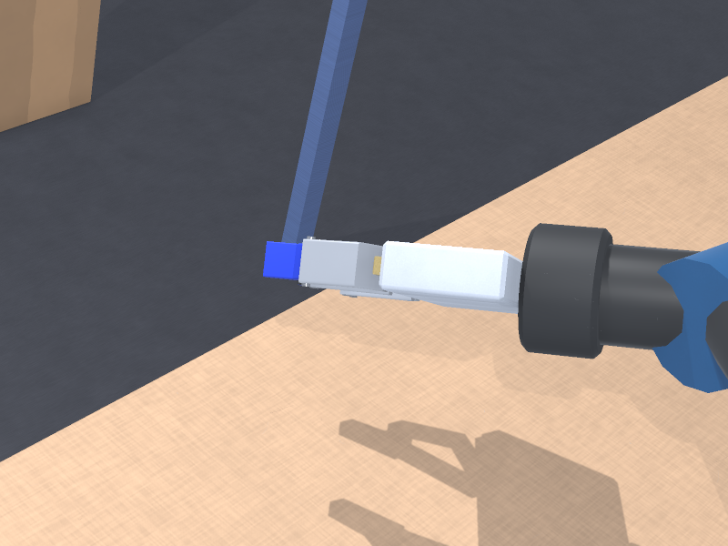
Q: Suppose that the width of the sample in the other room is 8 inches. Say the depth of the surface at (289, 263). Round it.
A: 29 inches
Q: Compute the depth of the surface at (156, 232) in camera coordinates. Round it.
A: 94 inches
